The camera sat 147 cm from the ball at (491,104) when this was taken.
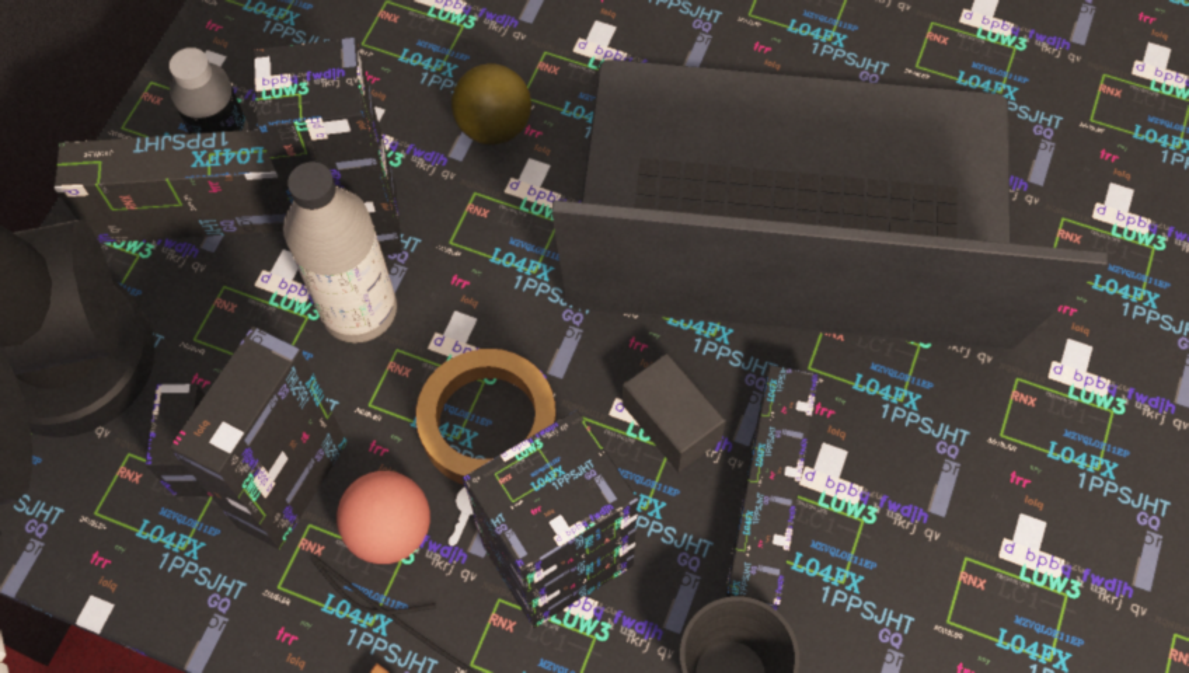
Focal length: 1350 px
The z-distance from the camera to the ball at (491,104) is 147 cm.
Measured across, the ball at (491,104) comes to 9 cm.
